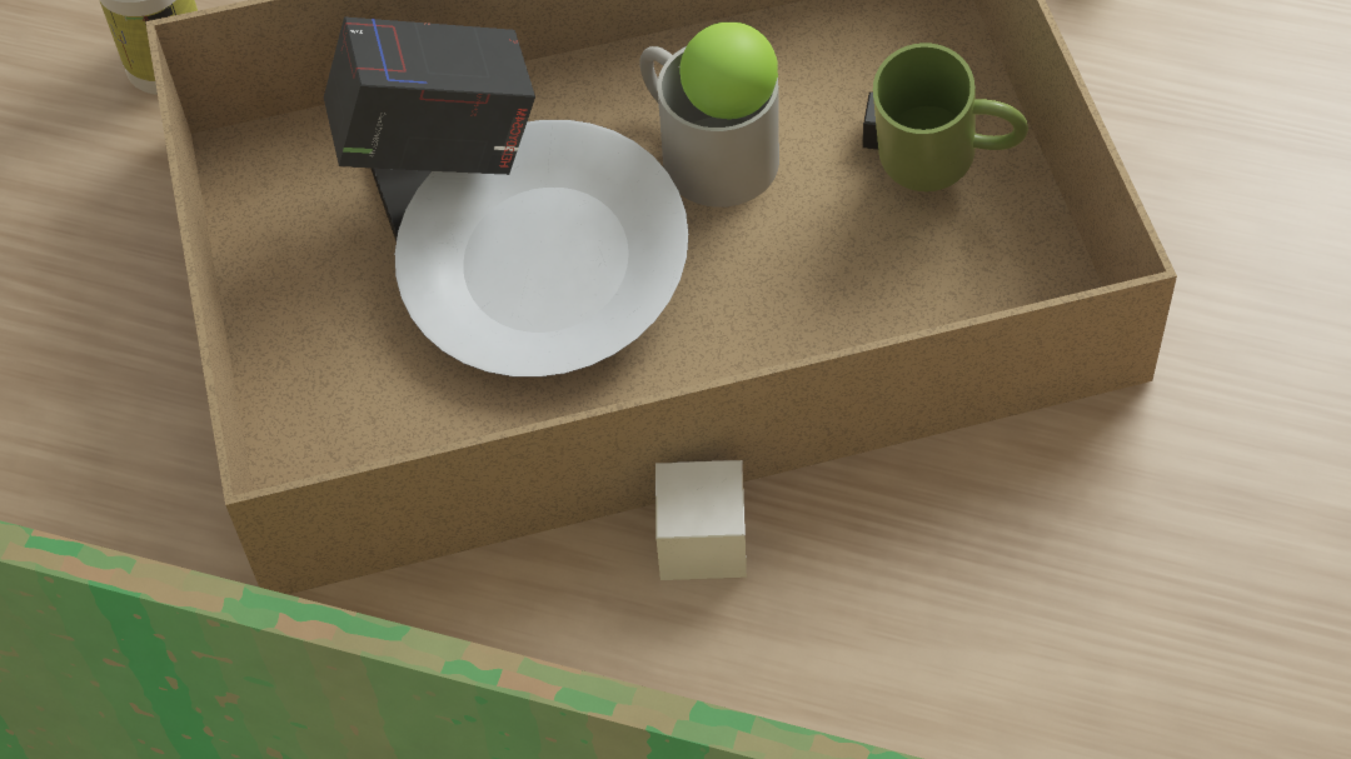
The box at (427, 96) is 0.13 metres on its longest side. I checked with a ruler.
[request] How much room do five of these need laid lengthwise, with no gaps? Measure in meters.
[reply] 0.65 metres
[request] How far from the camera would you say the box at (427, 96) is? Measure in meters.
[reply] around 1.38 metres
